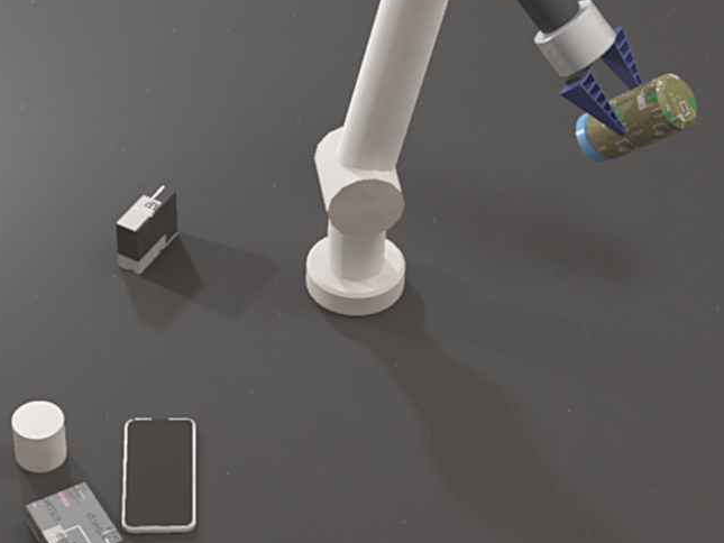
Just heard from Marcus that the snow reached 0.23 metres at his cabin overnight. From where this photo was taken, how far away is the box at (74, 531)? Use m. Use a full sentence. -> Relative to the camera, the box at (74, 531) sits at a depth of 2.25 metres.
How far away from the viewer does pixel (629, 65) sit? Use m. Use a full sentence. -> The distance from the camera to pixel (629, 65) is 2.47 metres.
